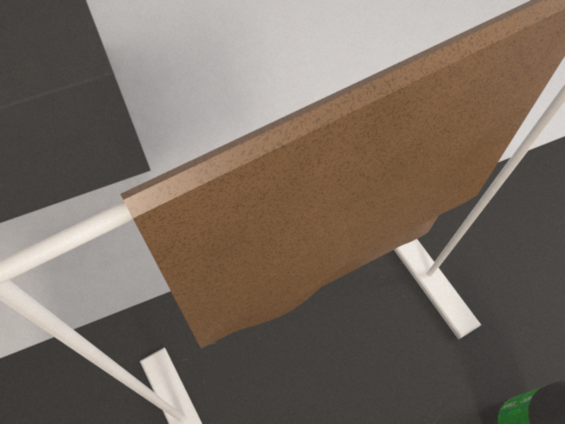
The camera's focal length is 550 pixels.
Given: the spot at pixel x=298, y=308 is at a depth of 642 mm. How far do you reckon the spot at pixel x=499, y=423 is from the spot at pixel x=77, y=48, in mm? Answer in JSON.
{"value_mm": 975}
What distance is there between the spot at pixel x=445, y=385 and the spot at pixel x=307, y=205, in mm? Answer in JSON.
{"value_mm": 434}
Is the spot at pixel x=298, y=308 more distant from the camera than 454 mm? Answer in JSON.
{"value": true}
